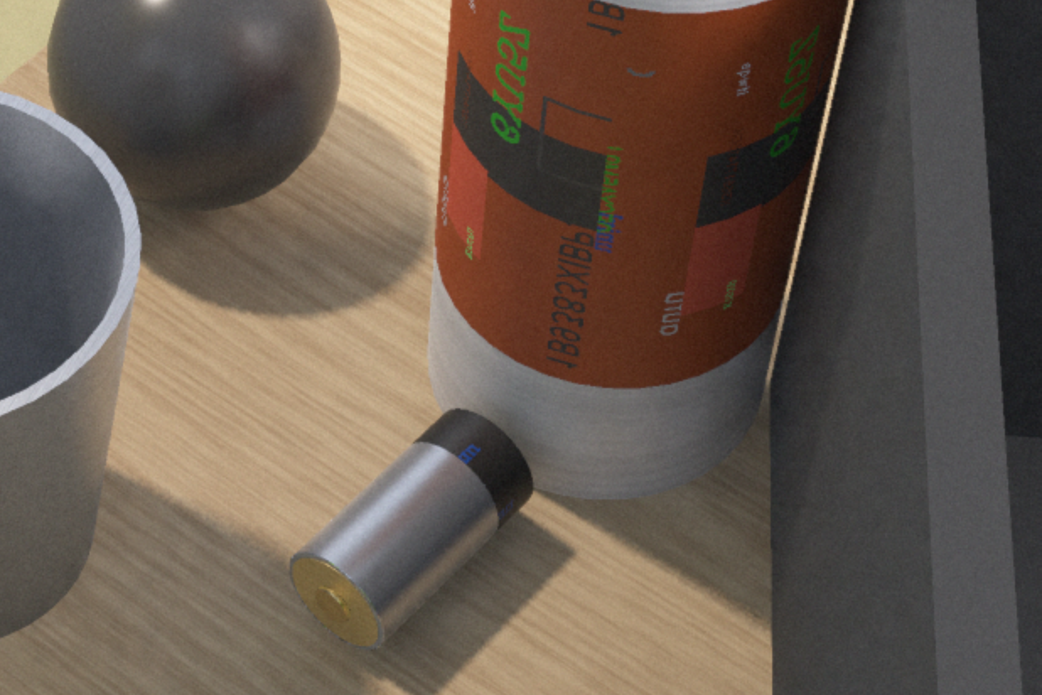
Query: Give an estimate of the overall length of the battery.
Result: roughly 5.5 centimeters
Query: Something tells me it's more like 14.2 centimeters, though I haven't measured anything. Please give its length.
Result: roughly 5.5 centimeters
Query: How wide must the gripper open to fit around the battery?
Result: roughly 2.6 centimeters
